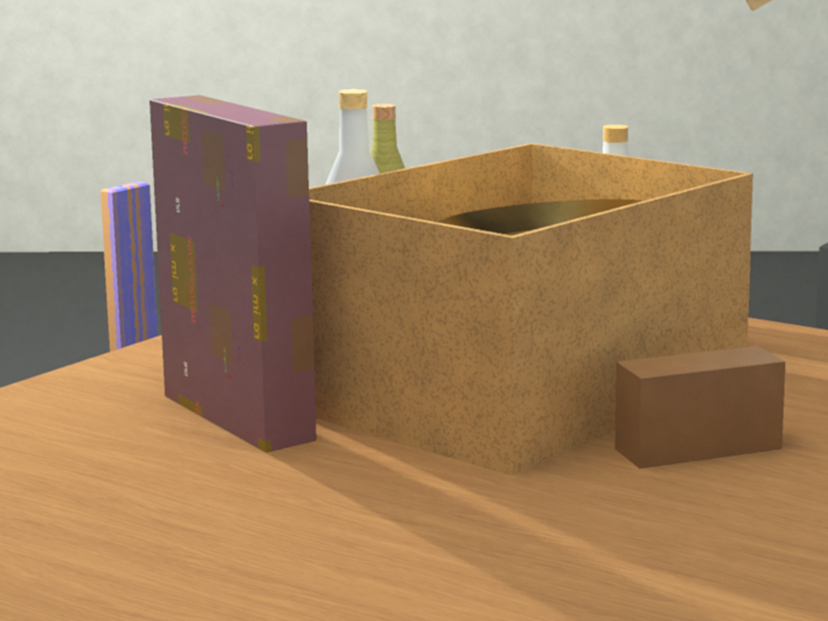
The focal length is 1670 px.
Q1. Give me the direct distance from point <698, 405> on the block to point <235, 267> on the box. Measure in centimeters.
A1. 45 cm

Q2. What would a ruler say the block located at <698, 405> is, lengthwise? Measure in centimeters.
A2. 16 cm

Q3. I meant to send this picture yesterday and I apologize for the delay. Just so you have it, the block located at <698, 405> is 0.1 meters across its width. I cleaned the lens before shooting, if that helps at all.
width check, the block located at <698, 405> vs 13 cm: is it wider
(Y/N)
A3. N

